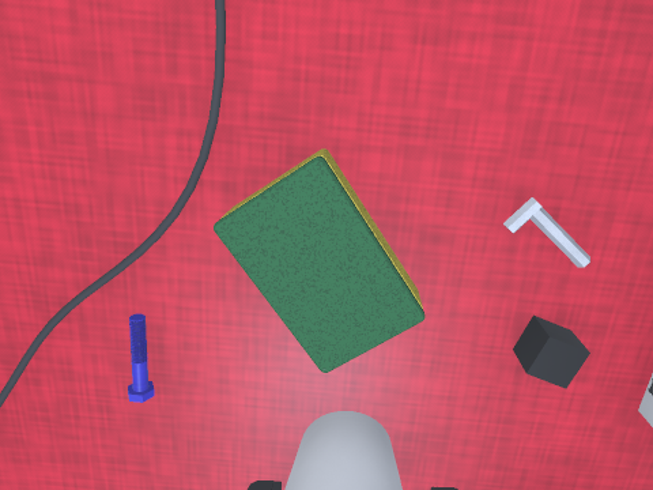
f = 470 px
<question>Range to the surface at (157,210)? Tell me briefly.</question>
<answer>The depth is 23 centimetres.</answer>
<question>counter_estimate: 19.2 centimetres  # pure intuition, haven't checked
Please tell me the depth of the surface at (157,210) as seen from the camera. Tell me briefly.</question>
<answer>Roughly 23 centimetres from the viewpoint.</answer>
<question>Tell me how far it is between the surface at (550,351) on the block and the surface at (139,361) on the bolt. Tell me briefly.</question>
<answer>It comes to 20.6 centimetres.</answer>
